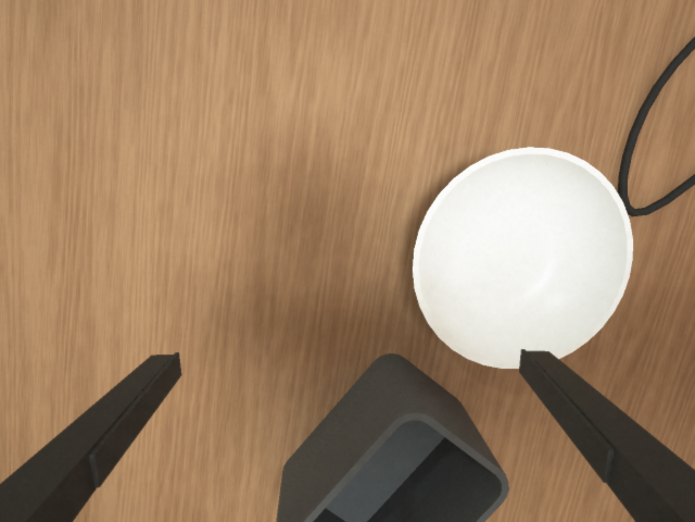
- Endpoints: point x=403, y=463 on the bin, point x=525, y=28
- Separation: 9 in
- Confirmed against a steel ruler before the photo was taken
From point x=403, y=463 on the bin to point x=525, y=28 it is 9 in.
